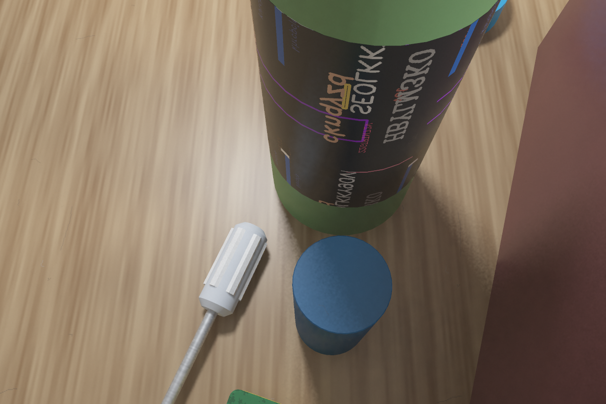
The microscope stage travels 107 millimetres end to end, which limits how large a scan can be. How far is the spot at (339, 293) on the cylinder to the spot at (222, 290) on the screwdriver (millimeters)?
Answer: 79
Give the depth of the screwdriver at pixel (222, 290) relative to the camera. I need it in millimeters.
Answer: 233
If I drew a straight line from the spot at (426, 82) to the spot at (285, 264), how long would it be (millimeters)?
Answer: 140
